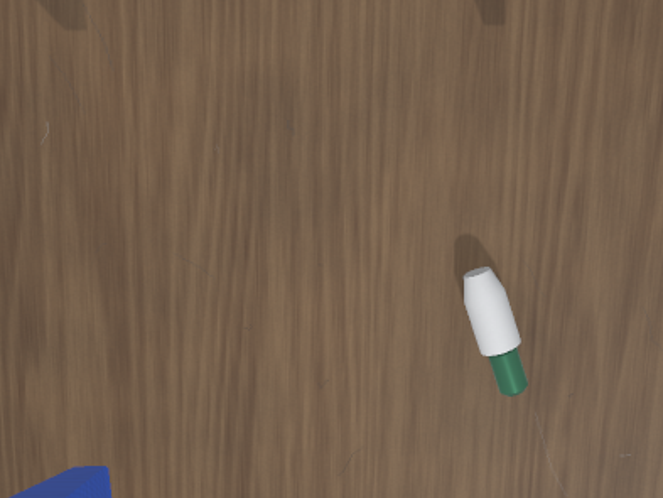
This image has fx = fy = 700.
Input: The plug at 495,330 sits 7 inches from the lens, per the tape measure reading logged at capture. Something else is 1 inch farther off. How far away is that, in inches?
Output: 8
